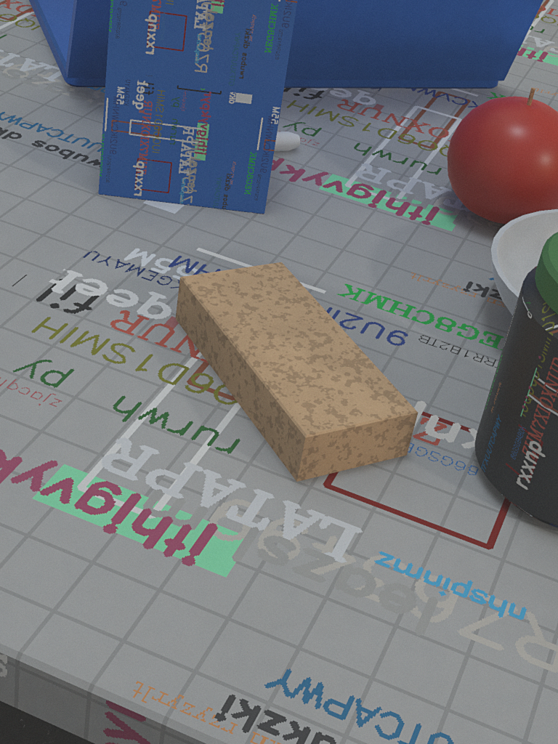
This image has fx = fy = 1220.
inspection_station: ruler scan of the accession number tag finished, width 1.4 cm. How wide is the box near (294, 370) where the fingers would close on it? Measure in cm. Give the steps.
Depth ≈ 56.3 cm
Edge pixels: (240, 405), (342, 330)
Apparent size = √((342 - 240)² + (405 - 330)²) = 127 px
True size = depth × apparent size / focal length = 56.3 × 127 / 1220 = 5.9 cm
